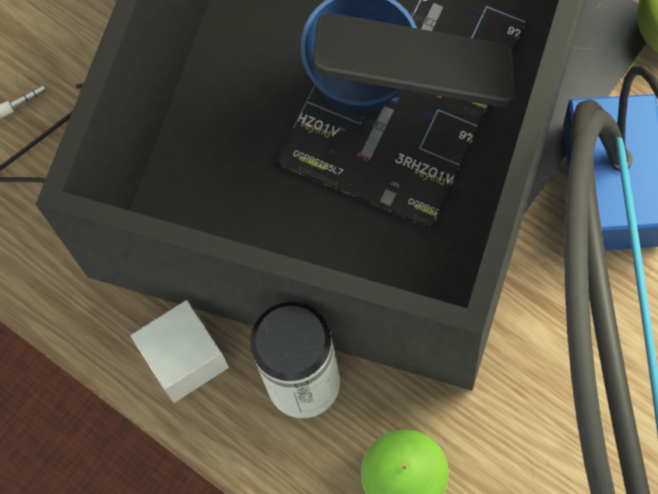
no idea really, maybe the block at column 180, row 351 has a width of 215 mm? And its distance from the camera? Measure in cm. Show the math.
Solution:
Physical size ≈ 4.6 cm
Edge pixels: (152, 369), (208, 333)
Apparent size = √((208 - 152)² + (369 - 333)²) = 67 px
Focal length ≈ 1560 px
Distance from the camera = focal length × physical size / apparent size = 1560 × 4.6 / 67 = 107.1 cm
